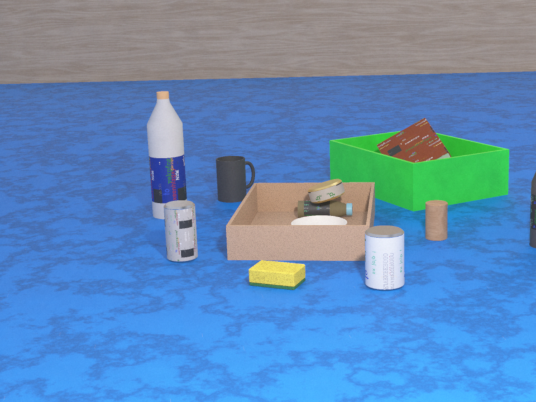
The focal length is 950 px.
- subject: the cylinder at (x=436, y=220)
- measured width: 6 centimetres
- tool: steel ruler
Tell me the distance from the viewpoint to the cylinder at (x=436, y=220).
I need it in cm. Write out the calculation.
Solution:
Actual size = 6.0 cm (given)
Opposite edges: (425, 220), (447, 220)
Size in the image = 447 - 425 = 22 px
Distance = focal length * actual size / size in the image = 950 * 6.0 / 22 = 259.1 cm
